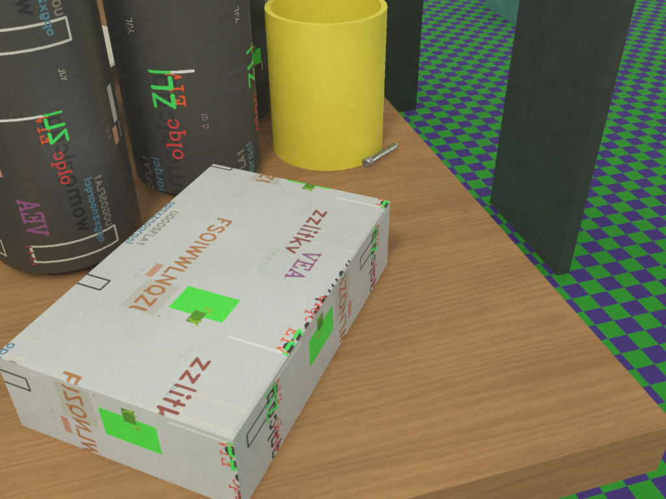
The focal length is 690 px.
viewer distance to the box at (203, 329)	23.5 cm.
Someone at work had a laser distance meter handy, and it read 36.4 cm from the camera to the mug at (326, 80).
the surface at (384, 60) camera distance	38.3 cm.
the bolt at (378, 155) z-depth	40.1 cm.
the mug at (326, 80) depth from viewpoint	36.4 cm.
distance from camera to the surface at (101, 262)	26.6 cm.
